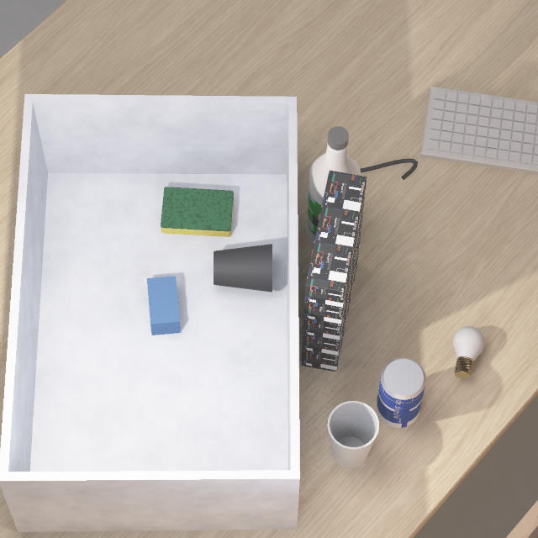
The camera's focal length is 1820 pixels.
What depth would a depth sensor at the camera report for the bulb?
Estimated at 2.74 m.
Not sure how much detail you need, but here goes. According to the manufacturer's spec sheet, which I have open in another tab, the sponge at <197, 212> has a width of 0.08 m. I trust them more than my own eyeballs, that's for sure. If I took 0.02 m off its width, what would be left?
It works out to 0.06 m.
